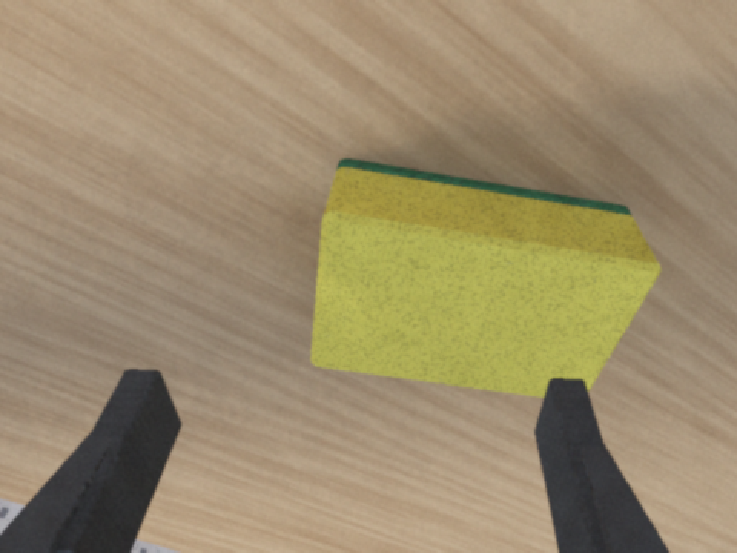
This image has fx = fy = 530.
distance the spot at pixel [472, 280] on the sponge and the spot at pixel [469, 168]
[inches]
1.7 inches
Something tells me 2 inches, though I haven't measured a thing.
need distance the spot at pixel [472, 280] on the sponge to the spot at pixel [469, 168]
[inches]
1.7 inches
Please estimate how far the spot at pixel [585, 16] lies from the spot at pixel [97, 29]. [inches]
5.8 inches
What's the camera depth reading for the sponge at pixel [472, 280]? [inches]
6.7 inches
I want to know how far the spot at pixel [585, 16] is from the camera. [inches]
6 inches
